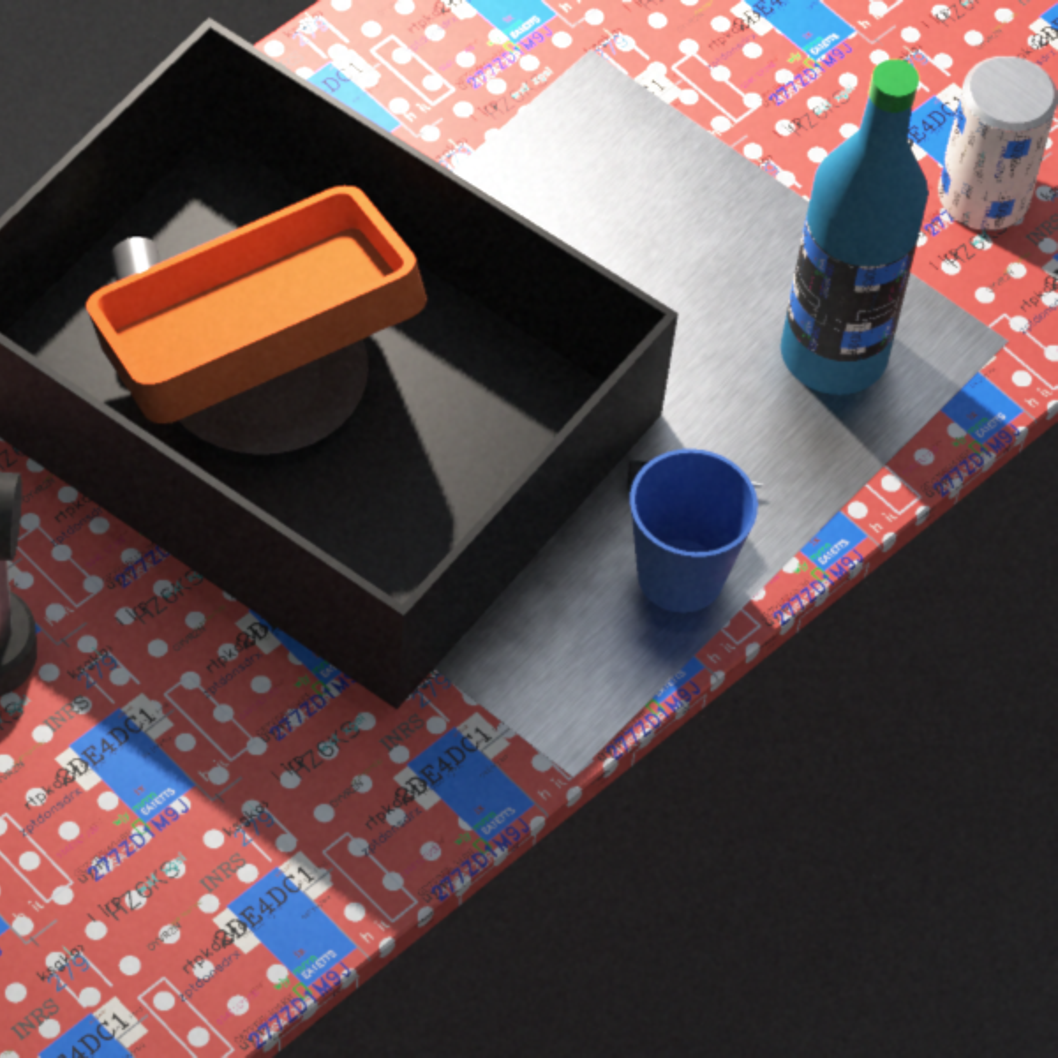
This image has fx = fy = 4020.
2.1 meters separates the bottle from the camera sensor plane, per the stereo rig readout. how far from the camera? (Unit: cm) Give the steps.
Depth: about 210.0 cm (as stated)
No estimate is needed, so the answer is 210.0 cm.
